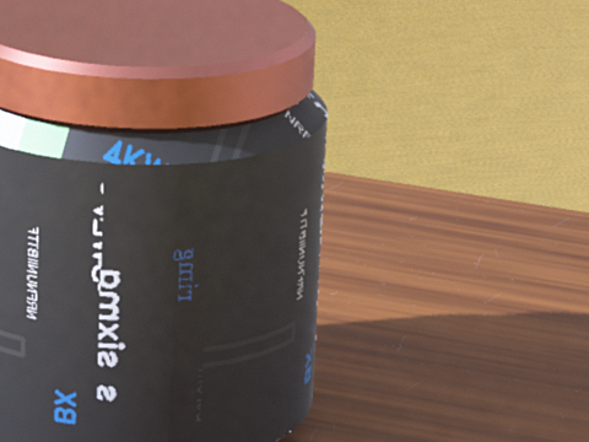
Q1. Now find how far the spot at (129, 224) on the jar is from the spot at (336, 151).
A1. 1799 mm.

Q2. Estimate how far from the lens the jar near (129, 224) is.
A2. 676 mm.

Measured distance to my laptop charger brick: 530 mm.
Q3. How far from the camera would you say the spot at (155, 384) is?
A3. 689 mm.

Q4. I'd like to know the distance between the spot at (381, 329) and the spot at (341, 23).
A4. 2038 mm.

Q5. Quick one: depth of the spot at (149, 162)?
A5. 672 mm.

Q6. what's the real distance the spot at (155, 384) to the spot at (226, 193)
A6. 46 mm.

